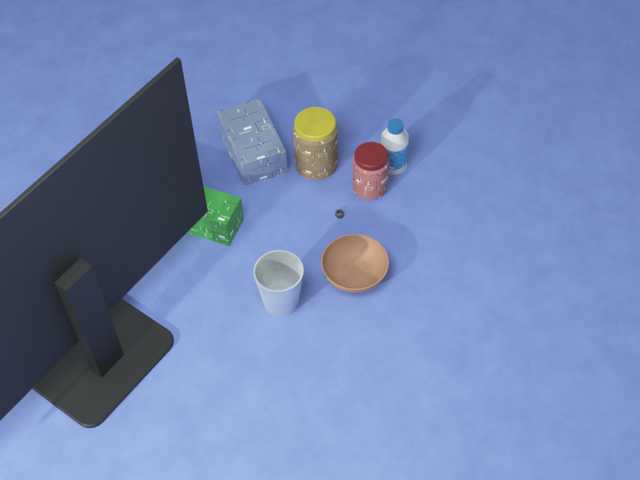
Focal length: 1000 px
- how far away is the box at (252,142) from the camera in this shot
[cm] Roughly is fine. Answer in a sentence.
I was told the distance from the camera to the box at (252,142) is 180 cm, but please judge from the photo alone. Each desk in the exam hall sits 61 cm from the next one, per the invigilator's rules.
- The range from the camera to the box at (252,142) is 192 cm.
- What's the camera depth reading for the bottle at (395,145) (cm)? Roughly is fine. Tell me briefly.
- The depth of the bottle at (395,145) is 188 cm.
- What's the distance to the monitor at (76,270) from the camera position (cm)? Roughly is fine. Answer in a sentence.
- Along the camera's viewing axis, the monitor at (76,270) is 149 cm out.
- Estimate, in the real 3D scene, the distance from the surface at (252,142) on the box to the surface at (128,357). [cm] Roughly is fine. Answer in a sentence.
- The Euclidean distance from the surface at (252,142) on the box to the surface at (128,357) measures 48 cm.
